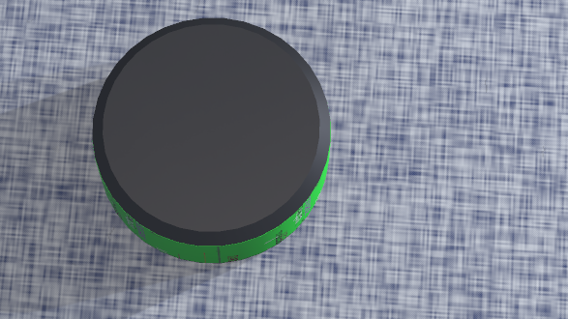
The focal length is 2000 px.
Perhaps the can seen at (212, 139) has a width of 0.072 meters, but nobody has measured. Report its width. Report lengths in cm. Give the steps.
Distance ≈ 70.9 cm
Edges: (93, 140), (330, 140)
Size in pixels = 330 - 93 = 237 px
Physical size = distance × size in pixels / focal length = 70.9 × 237 / 2000 = 8.4 cm
